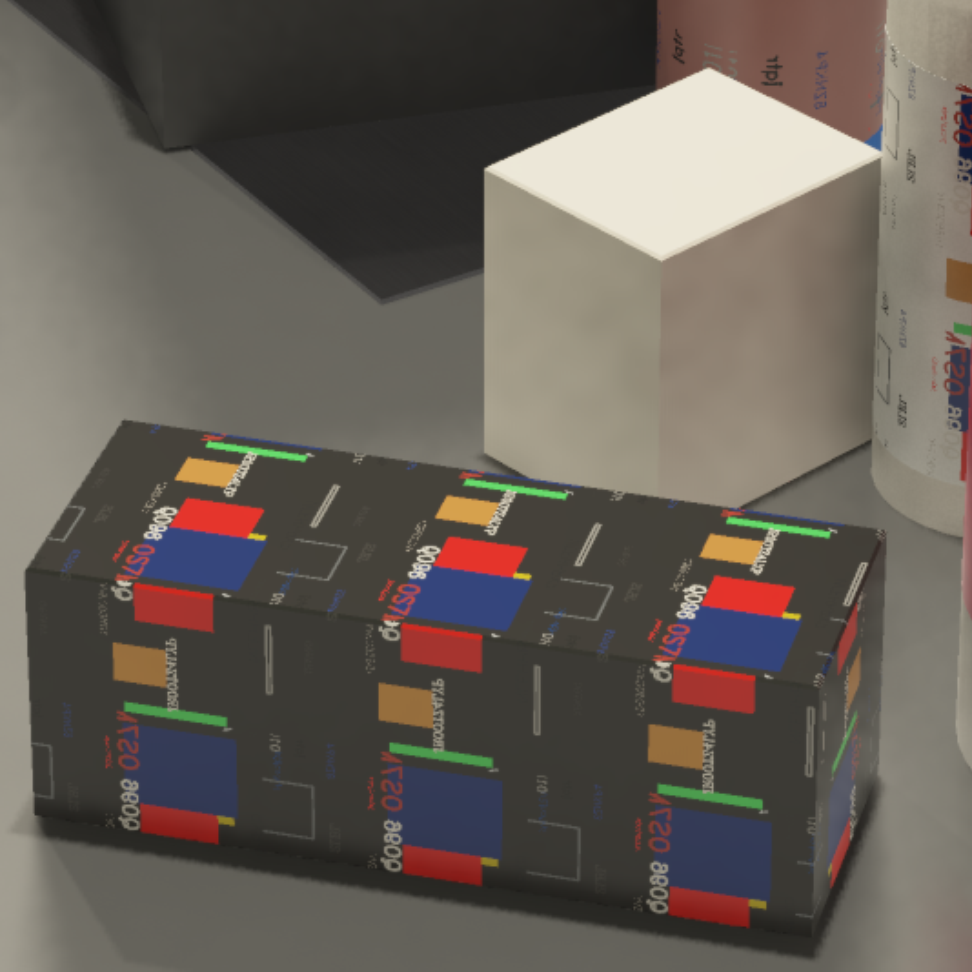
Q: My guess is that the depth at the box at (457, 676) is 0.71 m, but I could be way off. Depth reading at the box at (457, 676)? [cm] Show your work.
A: Physical size ≈ 9.5 cm
Edges: (421, 876), (480, 473)
Size in the image = sqrt((480 - 421)^2 + (876 - 473)^2) = 407 px
Focal length ≈ 6250 px
Depth = focal length * physical size / size in the image = 6250 * 9.5 / 407 = 145.9 cm
